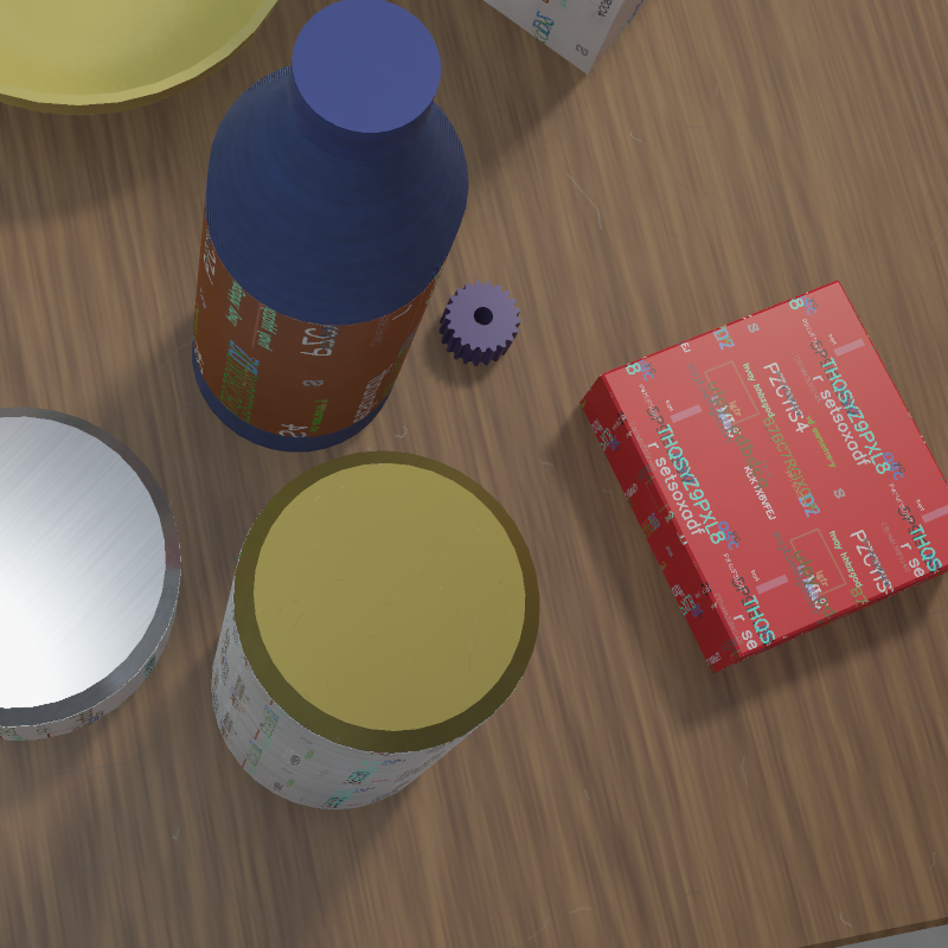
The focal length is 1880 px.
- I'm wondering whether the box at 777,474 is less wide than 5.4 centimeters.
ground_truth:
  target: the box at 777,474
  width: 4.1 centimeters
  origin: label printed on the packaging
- Yep
